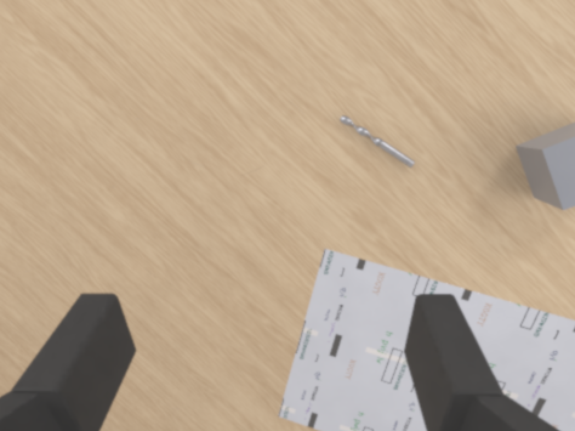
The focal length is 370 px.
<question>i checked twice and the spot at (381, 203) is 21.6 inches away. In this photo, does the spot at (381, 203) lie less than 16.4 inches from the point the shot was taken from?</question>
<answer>no</answer>
